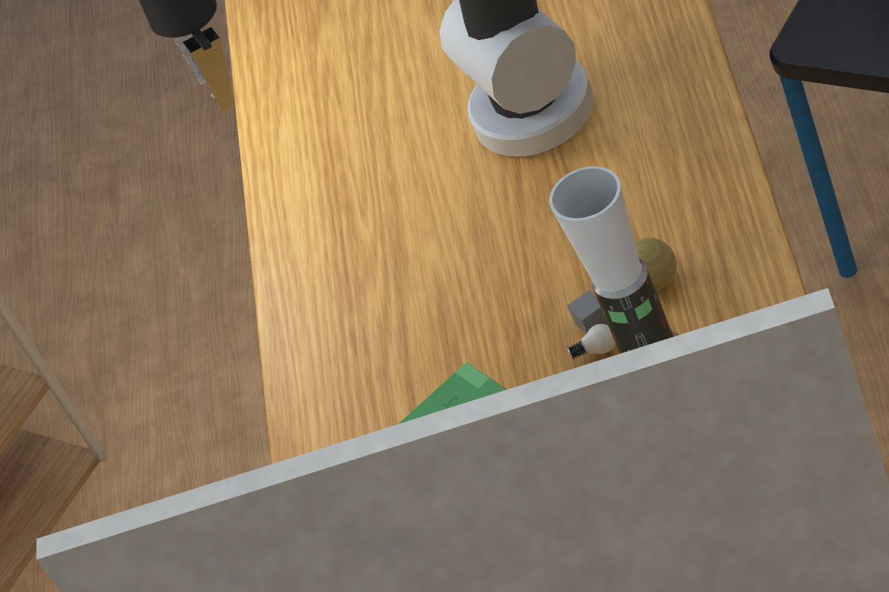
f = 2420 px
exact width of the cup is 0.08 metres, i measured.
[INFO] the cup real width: 0.08 metres
